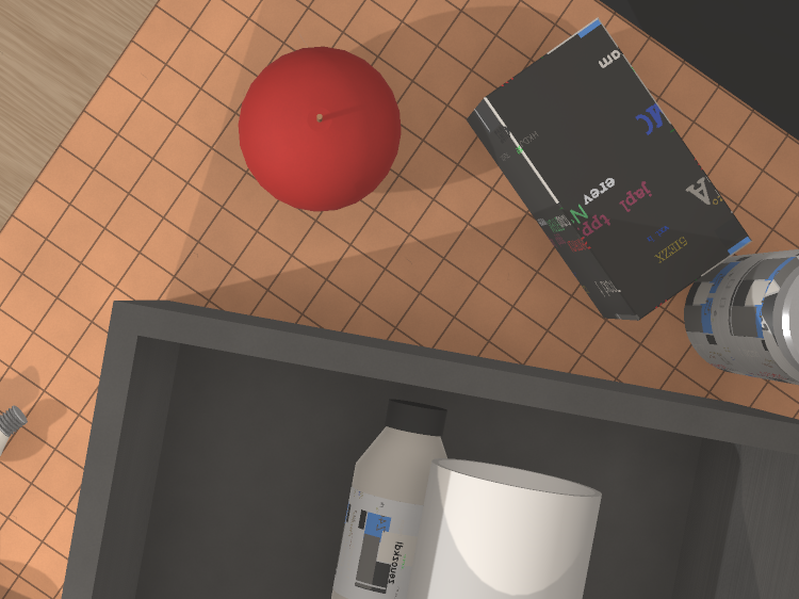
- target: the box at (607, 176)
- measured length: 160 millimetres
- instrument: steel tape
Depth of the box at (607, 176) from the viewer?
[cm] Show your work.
Real size ≈ 16.0 cm (as stated)
Opposite edges: (530, 65), (684, 288)
Apparent size = √((684 - 530)² + (288 - 65)²) = 271 px
Focal length ≈ 1300 px
Depth = focal length × real size / apparent size = 1300 × 16.0 / 271 = 76.8 cm
